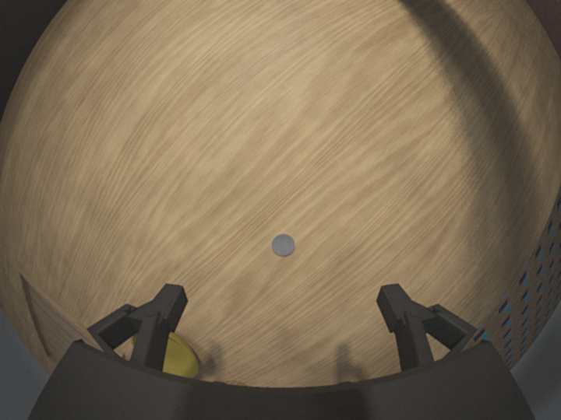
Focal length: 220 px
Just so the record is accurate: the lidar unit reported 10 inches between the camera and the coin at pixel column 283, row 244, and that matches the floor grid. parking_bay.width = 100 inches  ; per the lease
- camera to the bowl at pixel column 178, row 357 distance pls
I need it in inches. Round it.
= 11
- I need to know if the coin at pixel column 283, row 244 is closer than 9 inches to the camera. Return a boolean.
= false
